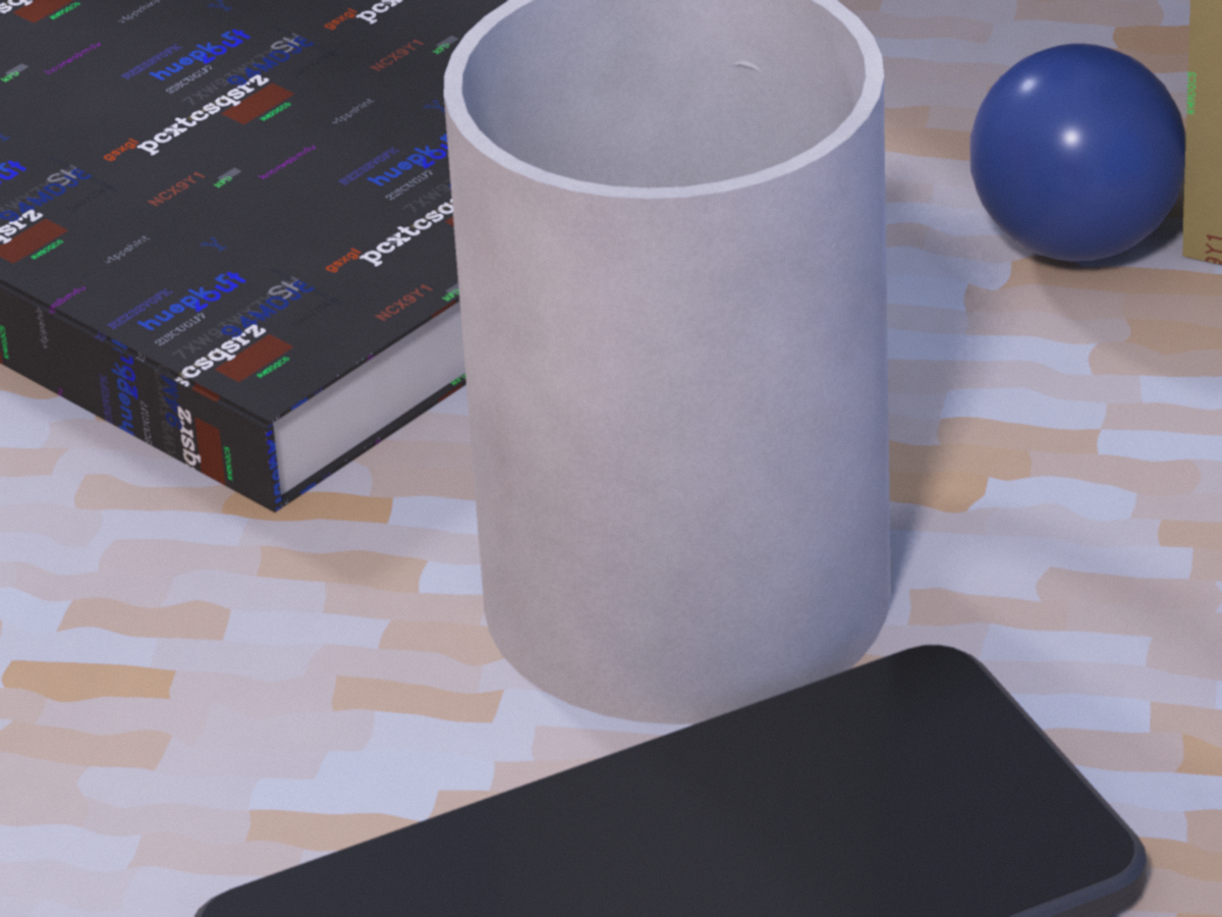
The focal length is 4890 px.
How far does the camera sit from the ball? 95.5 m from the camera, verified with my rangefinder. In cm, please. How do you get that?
95.5 m can't be right, so I'll go by the picture.
True size ~ 4.2 cm
Opposite edges: (969, 152), (1184, 152)
Apparent size = 1184 - 969 = 215 px
Distance from the camera = focal length * true size / apparent size = 4890 * 4.2 / 215 = 95.5 cm
